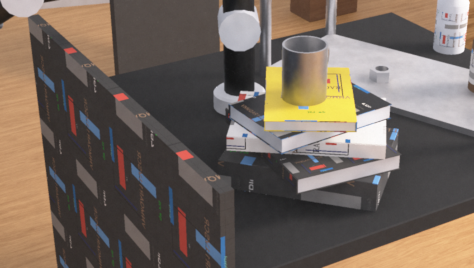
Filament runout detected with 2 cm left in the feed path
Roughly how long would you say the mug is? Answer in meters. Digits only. 0.11
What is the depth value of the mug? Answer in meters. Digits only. 1.35
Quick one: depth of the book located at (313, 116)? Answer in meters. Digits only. 1.35
